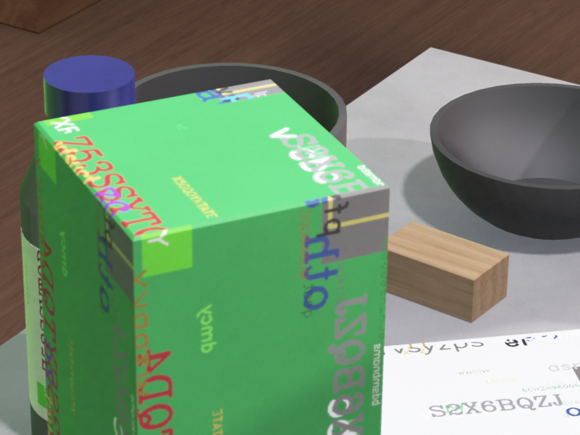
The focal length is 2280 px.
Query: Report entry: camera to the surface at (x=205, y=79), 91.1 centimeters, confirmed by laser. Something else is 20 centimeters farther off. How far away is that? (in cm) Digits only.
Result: 111.1
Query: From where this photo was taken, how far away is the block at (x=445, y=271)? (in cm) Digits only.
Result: 88.2
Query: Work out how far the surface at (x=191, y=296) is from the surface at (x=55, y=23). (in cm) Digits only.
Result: 215.9
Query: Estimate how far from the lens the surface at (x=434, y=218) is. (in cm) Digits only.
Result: 96.1
